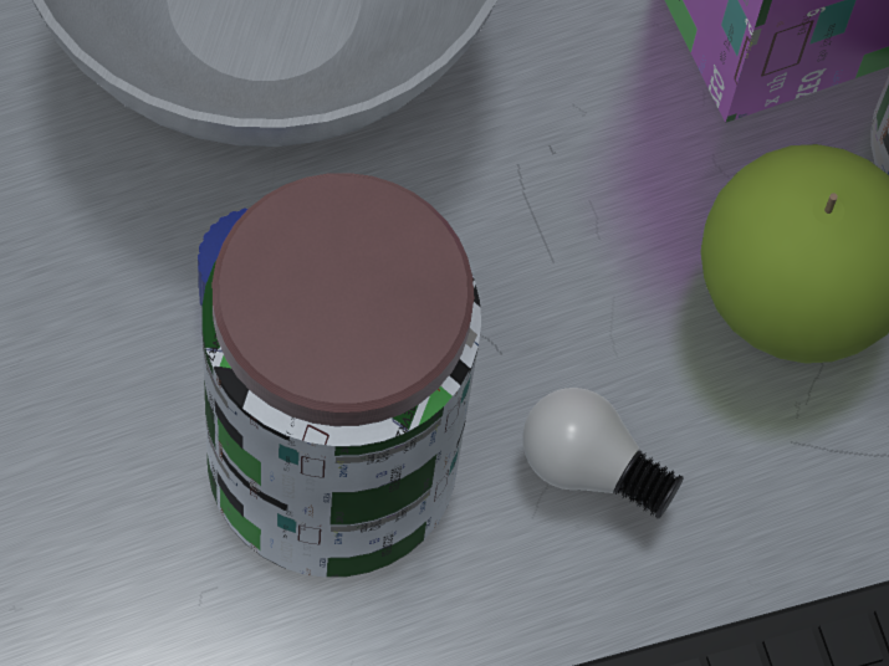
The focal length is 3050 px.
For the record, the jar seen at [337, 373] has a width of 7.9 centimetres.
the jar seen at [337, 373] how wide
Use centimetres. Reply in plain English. You said it's 7.9 centimetres.
